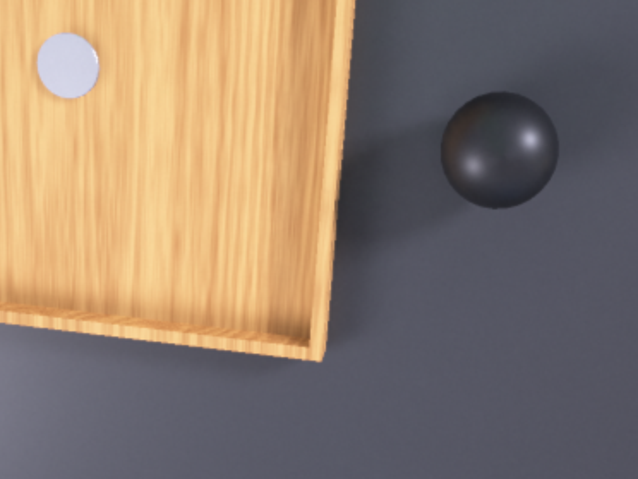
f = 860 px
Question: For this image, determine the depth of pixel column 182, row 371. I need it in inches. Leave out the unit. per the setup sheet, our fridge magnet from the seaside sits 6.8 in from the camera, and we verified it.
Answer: 13.9

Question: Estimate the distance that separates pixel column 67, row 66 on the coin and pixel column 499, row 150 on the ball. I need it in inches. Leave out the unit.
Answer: 6.4

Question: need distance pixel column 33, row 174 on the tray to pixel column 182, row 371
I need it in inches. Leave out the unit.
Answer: 3.9

